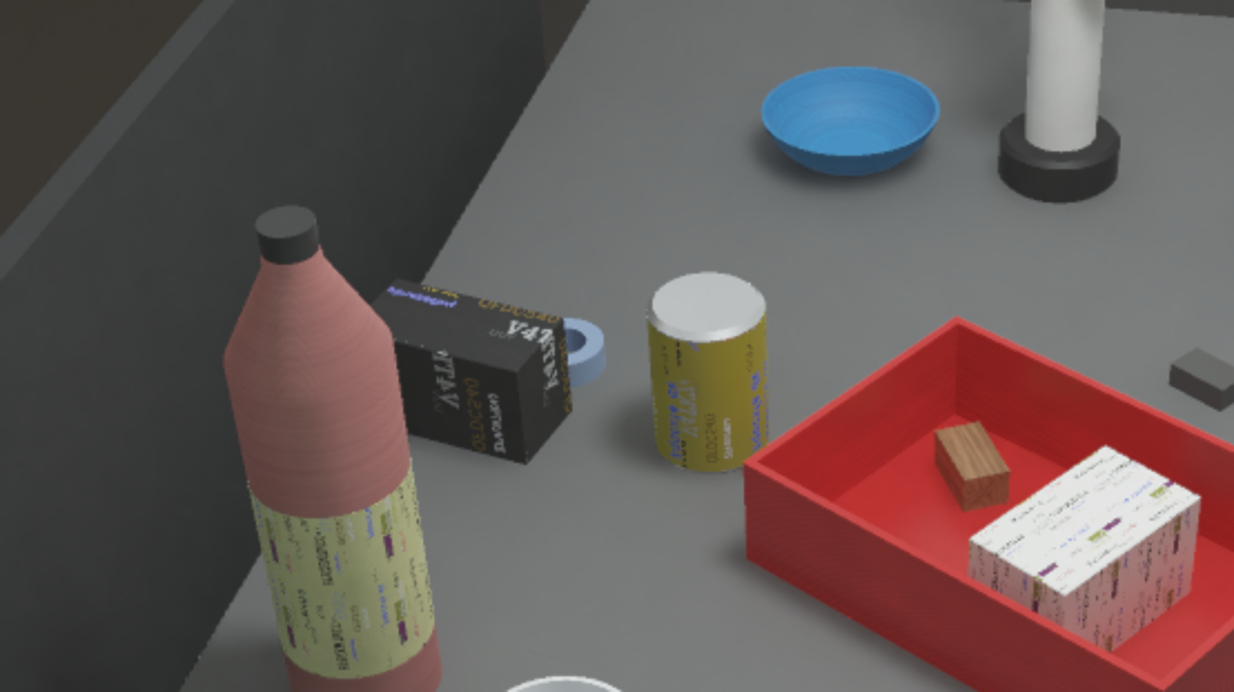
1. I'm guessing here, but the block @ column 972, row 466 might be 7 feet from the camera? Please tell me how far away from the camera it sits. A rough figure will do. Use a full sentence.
Along the camera's viewing axis, the block @ column 972, row 466 is 5 feet out.
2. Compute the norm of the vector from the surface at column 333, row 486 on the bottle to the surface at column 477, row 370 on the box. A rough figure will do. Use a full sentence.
Going straight from the surface at column 333, row 486 on the bottle to the surface at column 477, row 370 on the box covers 1 foot.
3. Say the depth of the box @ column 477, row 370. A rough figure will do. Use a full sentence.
Measured from the camera, the box @ column 477, row 370 is 5 feet away.
